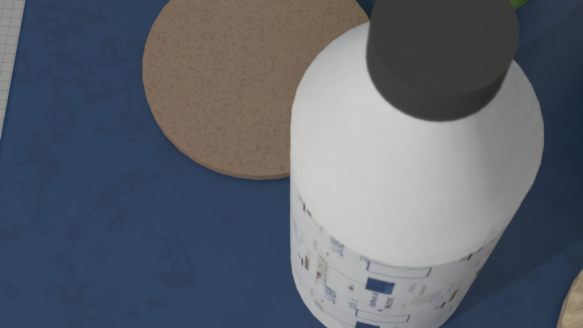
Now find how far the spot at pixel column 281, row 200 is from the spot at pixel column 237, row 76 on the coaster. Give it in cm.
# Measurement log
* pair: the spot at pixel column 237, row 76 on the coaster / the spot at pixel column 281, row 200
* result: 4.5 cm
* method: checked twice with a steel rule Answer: 4.5 cm.
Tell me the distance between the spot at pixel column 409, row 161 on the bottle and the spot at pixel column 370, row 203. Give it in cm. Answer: ~1.5 cm.
